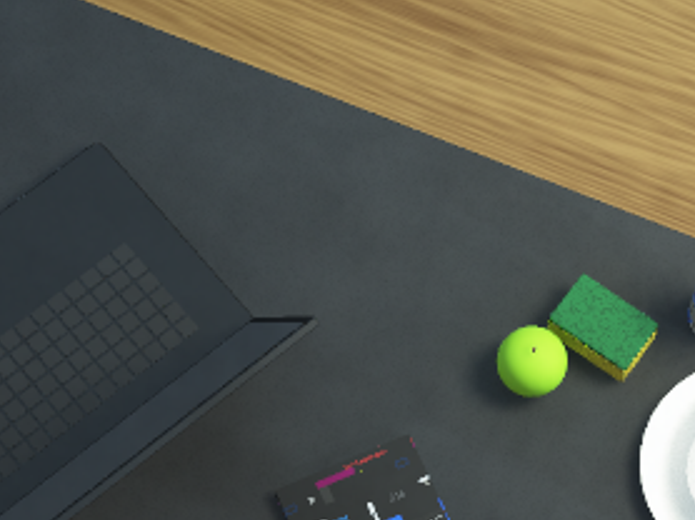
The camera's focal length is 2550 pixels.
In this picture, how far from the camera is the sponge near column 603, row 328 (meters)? 2.32
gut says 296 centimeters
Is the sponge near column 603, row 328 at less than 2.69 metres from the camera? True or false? True
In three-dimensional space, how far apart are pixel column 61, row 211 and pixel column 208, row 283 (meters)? 0.16
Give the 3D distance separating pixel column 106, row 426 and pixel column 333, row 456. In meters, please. 0.21
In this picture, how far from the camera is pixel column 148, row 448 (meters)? 2.11
